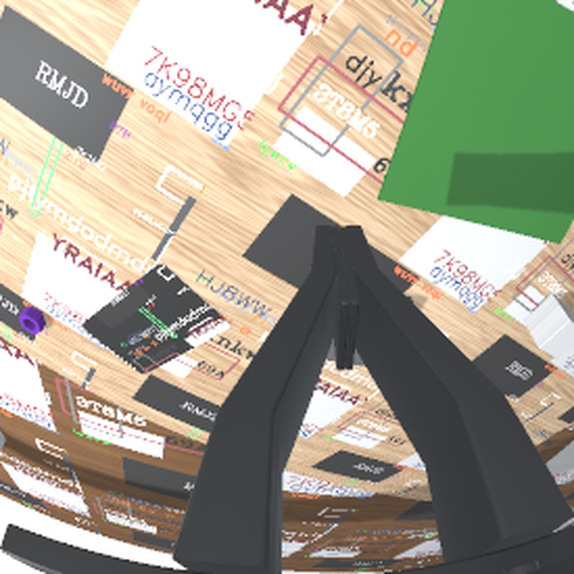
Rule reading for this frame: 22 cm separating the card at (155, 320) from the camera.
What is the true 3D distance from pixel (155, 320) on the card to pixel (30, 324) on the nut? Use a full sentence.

In the real scene, pixel (155, 320) on the card and pixel (30, 324) on the nut are separated by 9.5 cm, point to point.

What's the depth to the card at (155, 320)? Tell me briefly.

The scene depth at the card at (155, 320) is 22 cm.

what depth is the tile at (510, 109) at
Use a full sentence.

Along the camera's viewing axis, the tile at (510, 109) is 13.6 cm out.

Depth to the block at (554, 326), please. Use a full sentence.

Measured from the camera, the block at (554, 326) is 19.3 cm away.

